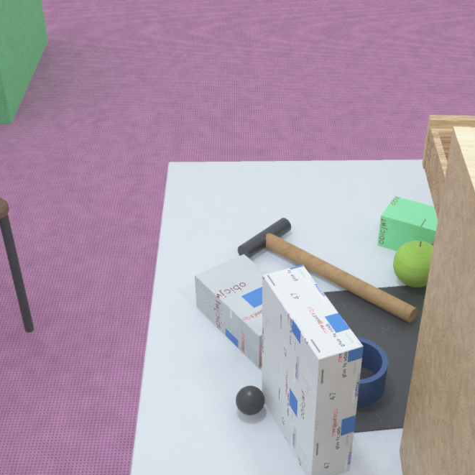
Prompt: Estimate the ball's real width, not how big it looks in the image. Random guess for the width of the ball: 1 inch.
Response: About 1.5 inches.

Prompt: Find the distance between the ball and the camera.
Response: Its depth is about 43.1 inches.

